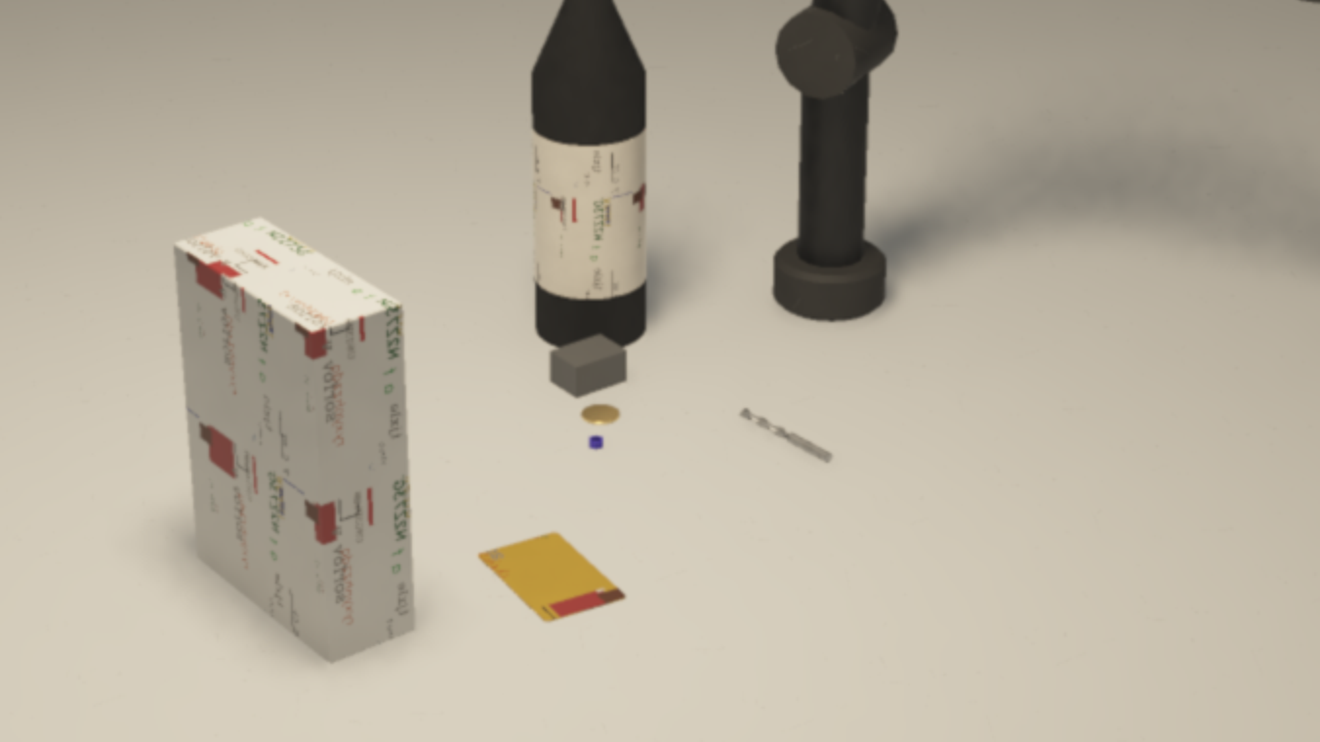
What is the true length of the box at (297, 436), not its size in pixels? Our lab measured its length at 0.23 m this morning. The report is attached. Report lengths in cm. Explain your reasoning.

Physical span ≈ 23.0 cm (given)
There's nothing to calculate: the length is 23.0 cm.
